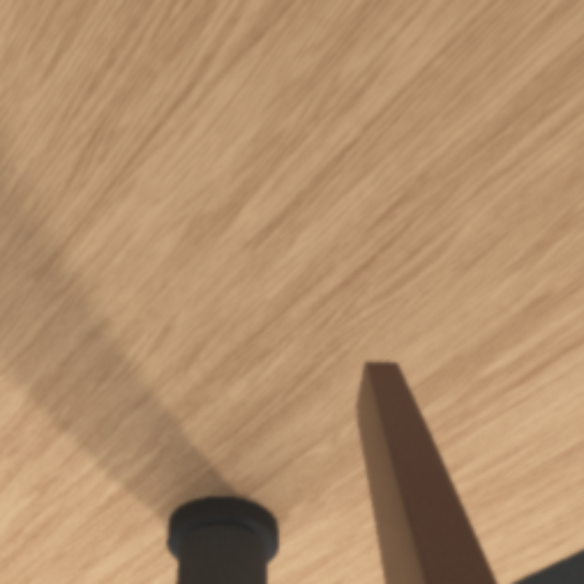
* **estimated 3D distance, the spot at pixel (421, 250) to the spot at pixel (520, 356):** 4.5 inches
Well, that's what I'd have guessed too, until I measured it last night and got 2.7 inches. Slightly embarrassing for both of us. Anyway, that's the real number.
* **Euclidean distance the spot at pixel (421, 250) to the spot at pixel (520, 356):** 2.7 inches
